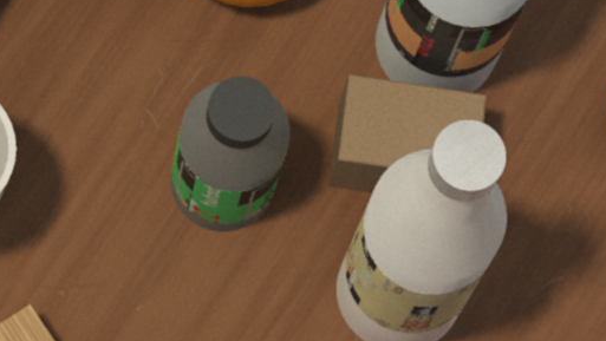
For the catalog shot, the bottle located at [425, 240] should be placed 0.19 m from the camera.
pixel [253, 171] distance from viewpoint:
1.47 m
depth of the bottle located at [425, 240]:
1.39 m
